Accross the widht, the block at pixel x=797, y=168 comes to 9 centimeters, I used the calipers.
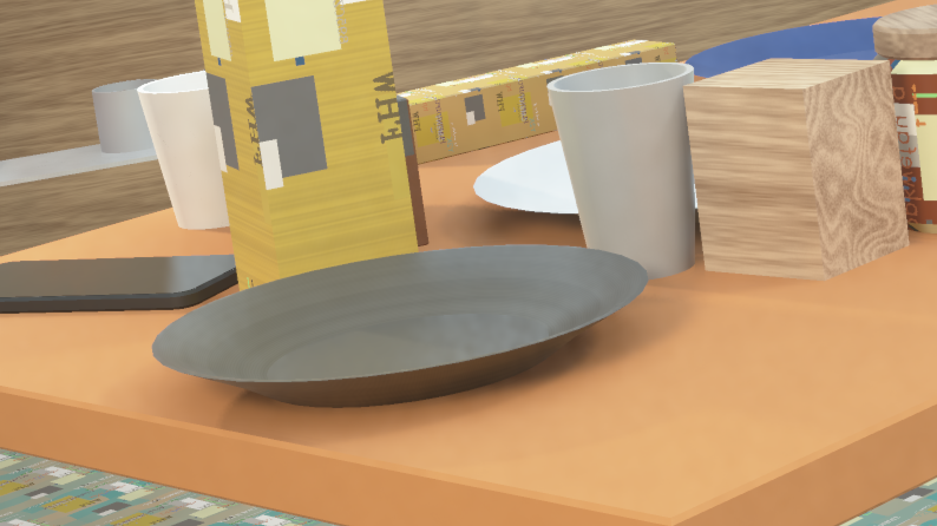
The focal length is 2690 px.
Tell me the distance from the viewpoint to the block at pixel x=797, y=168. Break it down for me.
Real size ≈ 9.0 cm (as stated)
Opposite edges: (694, 180), (899, 158)
Size in the image = √((899 - 694)² + (180 - 158)²) = 206 px
Distance = focal length × real size / size in the image = 2690 × 9.0 / 206 = 117.5 cm
